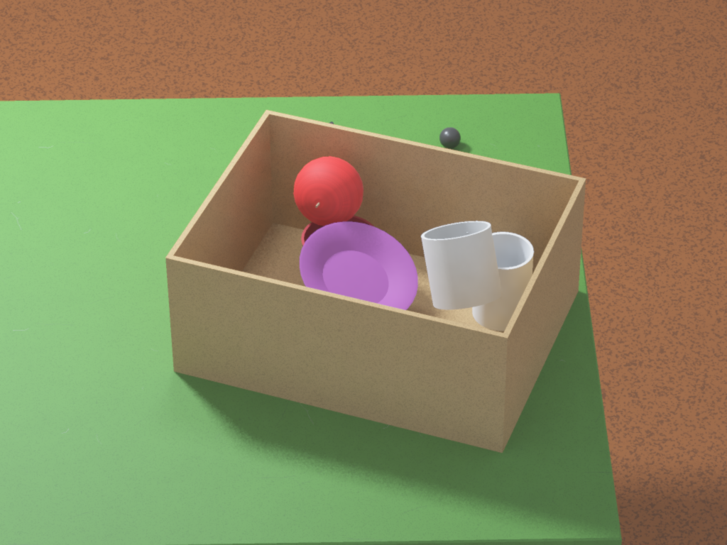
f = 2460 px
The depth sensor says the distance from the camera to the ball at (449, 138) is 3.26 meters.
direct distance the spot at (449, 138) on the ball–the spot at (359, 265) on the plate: 0.37 meters
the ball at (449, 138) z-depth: 3.26 meters
